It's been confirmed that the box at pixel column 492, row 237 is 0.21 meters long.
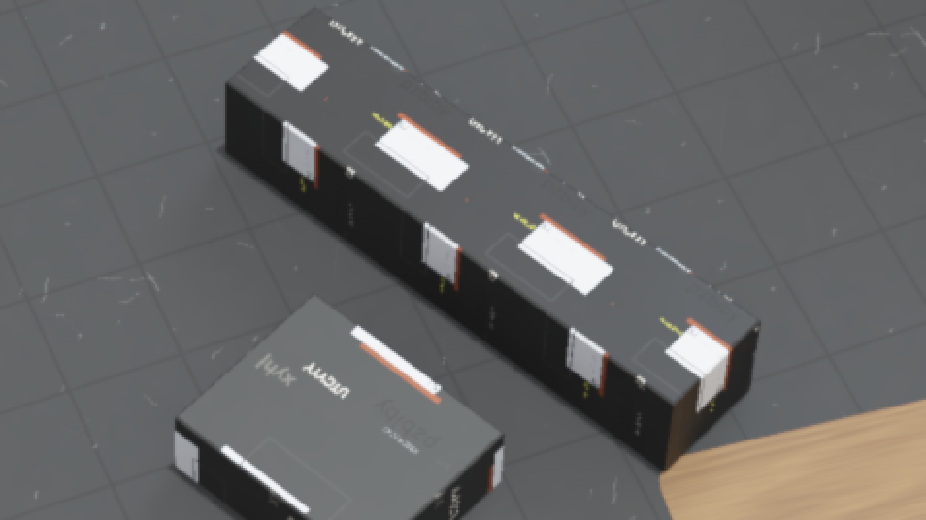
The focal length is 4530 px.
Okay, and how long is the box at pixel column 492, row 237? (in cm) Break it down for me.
Physical span ~ 21.0 cm (from the question)
So the length is 21.0 cm.
